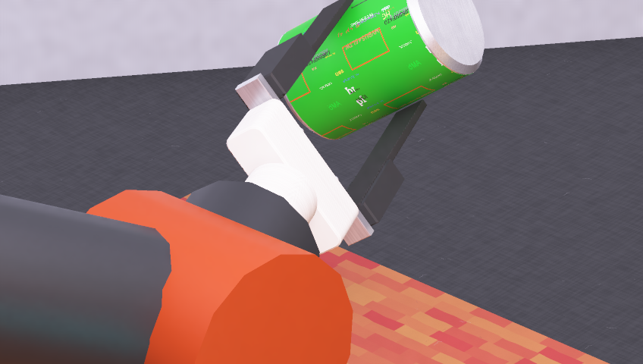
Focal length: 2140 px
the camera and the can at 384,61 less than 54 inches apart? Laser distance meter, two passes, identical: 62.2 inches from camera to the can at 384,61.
no
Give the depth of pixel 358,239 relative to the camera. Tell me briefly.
Measured from the camera, pixel 358,239 is 59.5 inches away.
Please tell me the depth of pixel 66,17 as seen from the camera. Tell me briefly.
Relative to the camera, pixel 66,17 sits at a depth of 174.9 inches.
